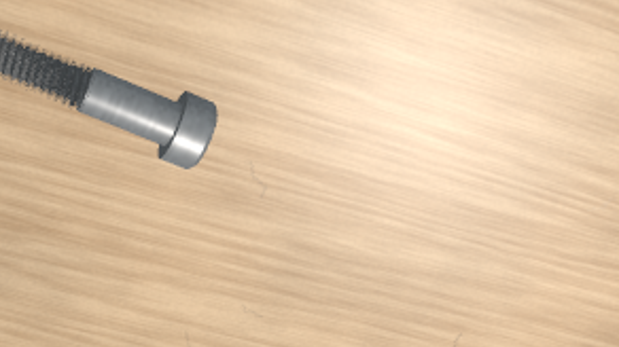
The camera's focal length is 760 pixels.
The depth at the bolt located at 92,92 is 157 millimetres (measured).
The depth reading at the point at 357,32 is 174 millimetres.
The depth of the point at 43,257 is 192 millimetres.
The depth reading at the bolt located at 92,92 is 157 millimetres.
